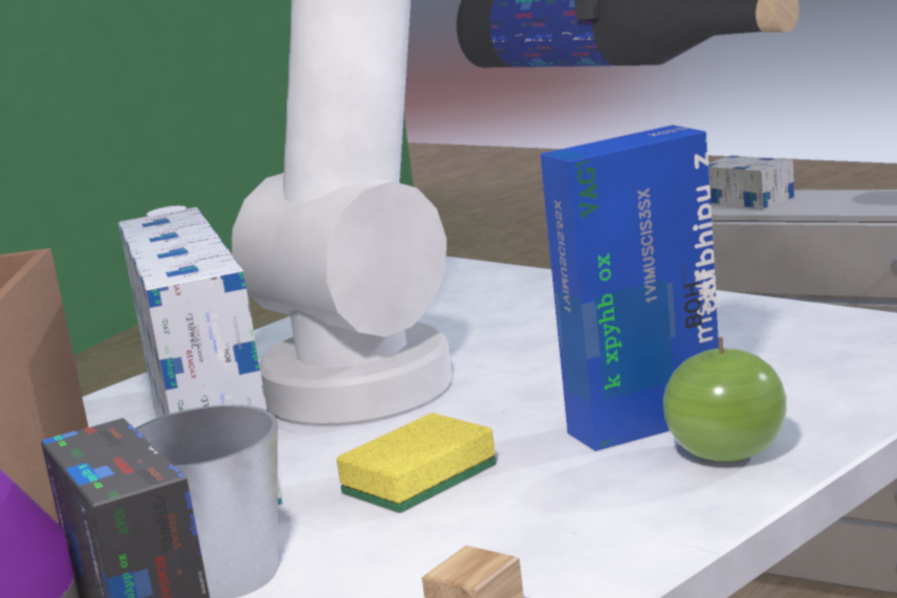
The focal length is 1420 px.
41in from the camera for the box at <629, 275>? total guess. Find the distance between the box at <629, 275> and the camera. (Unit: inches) 34in.
